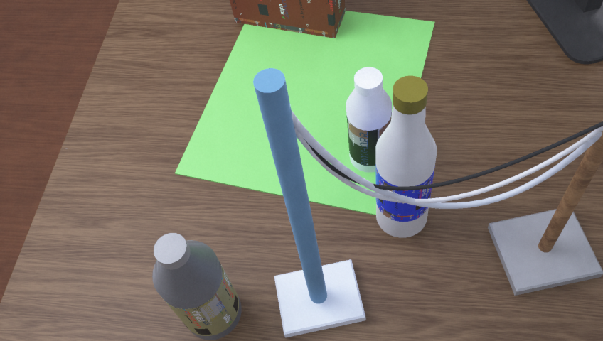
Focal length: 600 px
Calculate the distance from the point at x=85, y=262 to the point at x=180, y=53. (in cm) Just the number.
34.3

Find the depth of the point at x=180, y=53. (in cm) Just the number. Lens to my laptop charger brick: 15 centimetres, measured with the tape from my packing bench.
89.9

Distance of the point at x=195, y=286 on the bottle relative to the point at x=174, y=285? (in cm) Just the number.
1.9

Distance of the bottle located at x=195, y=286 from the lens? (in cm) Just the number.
55.8

